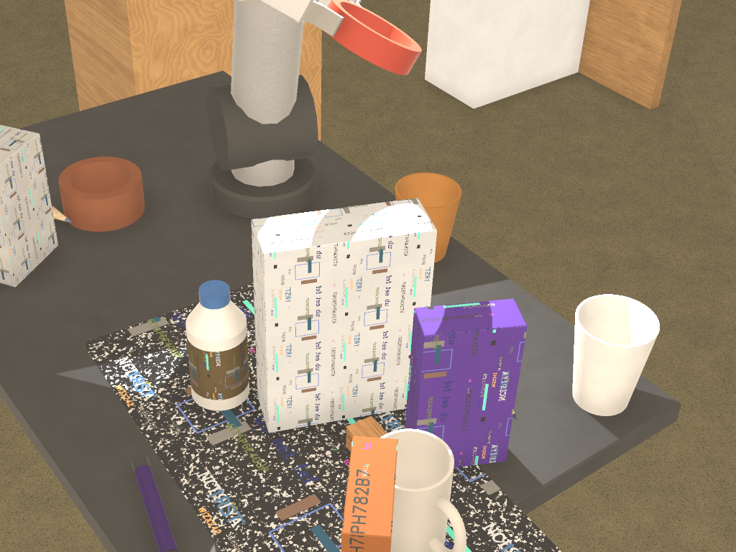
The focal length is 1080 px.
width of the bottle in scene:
58 mm
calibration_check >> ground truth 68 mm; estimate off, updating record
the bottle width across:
68 mm
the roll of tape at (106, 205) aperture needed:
115 mm
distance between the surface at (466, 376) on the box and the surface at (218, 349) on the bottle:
289 mm
